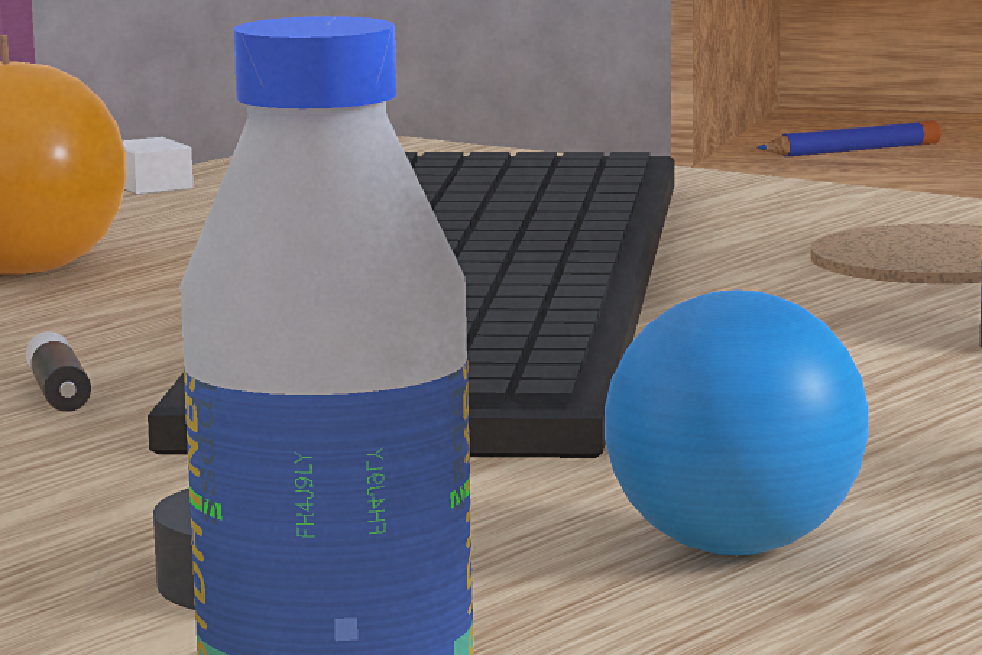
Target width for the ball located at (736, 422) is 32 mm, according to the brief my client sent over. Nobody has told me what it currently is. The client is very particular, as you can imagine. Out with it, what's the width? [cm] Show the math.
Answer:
Depth ≈ 80.9 cm
Endpoints: (605, 422), (867, 422)
Apparent size = 867 - 605 = 262 px
Focal length ≈ 3270 px
Actual size = depth × apparent size / focal length = 80.9 × 262 / 3270 = 6.5 cm
